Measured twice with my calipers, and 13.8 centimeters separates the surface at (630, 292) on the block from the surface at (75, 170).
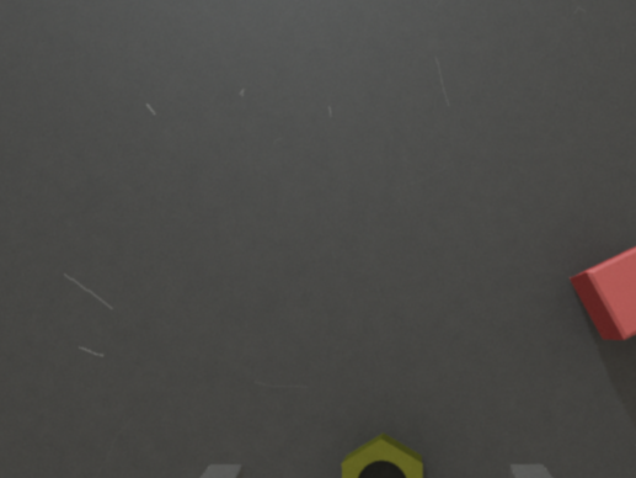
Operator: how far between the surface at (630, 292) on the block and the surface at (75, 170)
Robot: 13.8 centimeters
